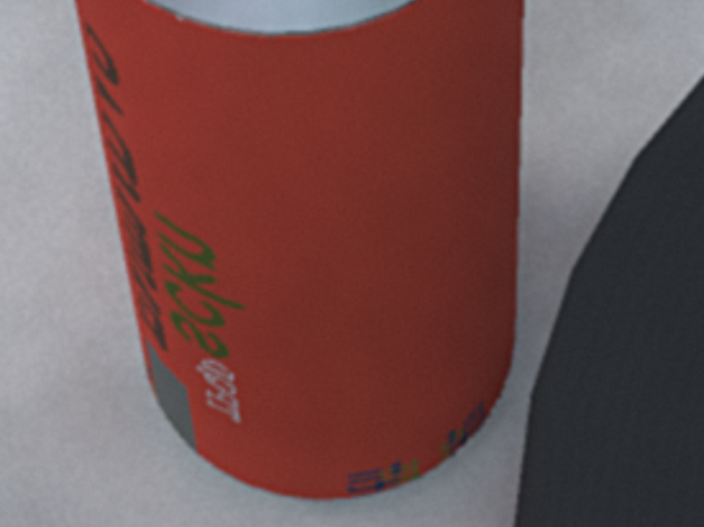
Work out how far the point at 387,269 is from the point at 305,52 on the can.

Roughly 5.5 cm.

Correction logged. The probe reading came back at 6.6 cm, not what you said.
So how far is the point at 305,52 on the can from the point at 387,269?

I get 6.6 cm.

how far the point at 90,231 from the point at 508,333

It comes to 8.2 cm.

